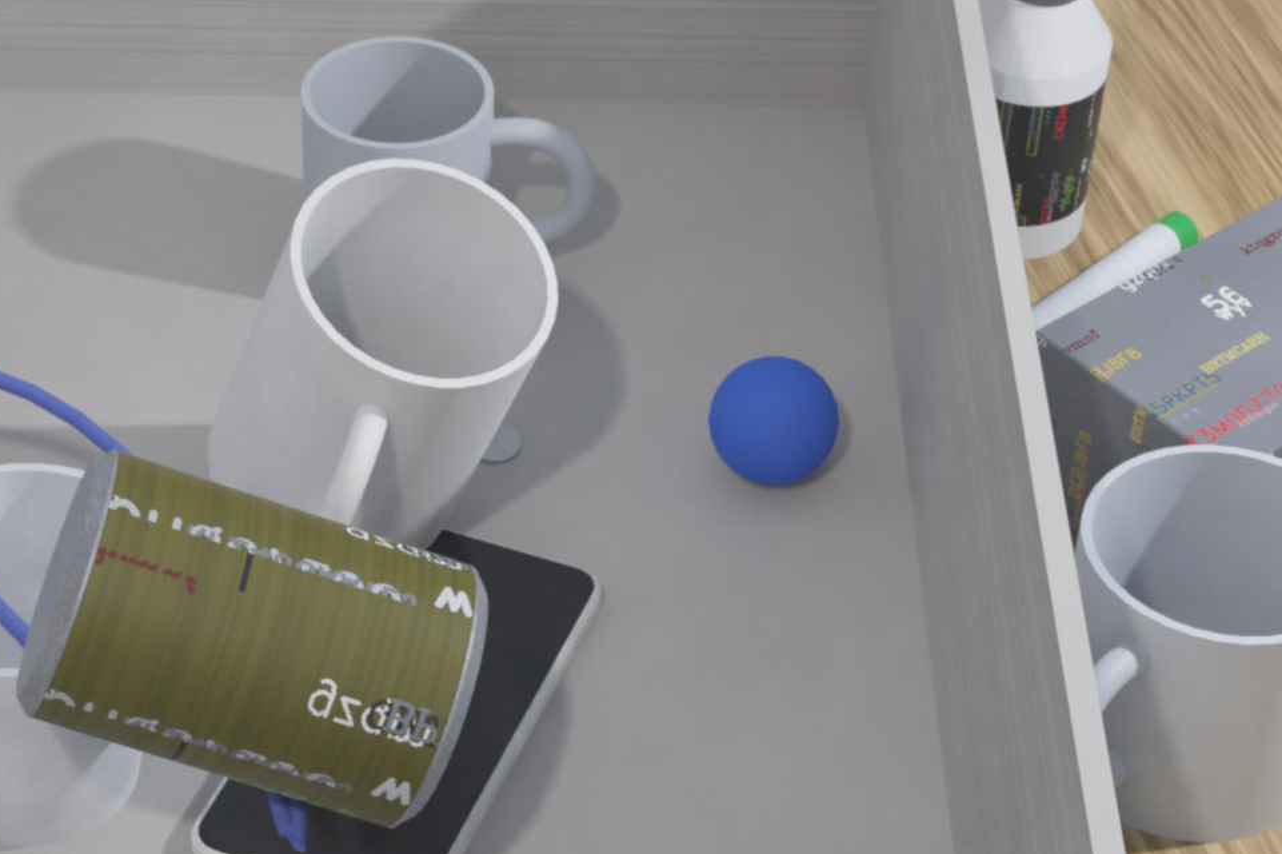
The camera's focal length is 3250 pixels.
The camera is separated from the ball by 105.3 cm.
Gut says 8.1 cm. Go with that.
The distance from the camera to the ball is 105.3 cm.
